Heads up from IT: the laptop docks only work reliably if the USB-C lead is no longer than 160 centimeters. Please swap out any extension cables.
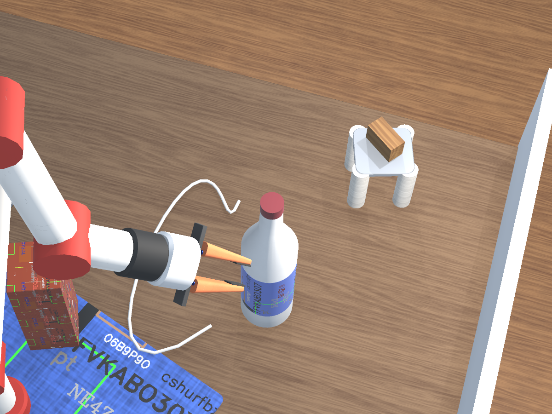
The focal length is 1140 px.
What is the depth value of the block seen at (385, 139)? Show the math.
True span ≈ 6.3 cm
Edge pixels: (370, 123), (399, 155)
Apparent span = √((399 − 370)² + (155 − 123)²) = 43 px
Distance from the camera = focal length × true span / apparent span = 1140 × 6.3 / 43 = 167.0 cm
